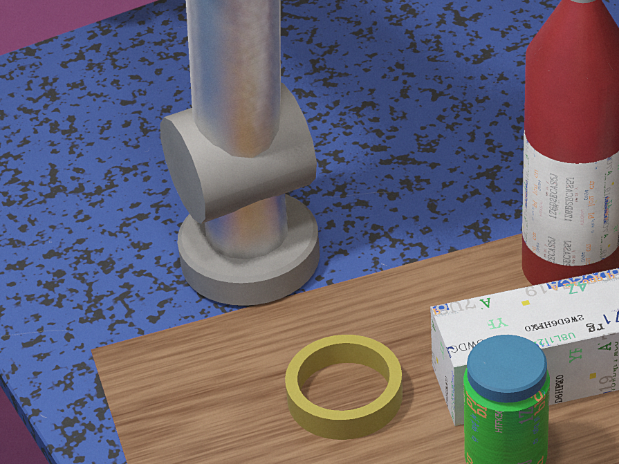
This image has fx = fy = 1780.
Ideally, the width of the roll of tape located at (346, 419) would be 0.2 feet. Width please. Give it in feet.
0.3
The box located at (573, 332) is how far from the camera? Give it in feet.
4.7
